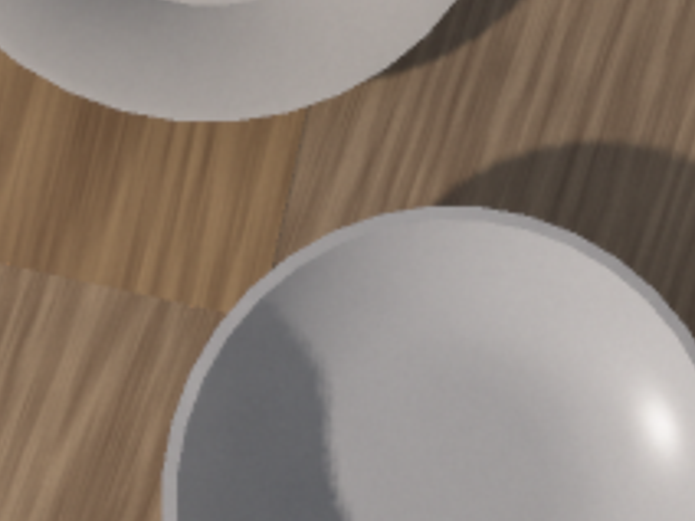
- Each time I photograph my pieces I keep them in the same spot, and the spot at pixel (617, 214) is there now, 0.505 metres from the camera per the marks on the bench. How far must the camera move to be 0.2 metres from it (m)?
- 0.305 metres.
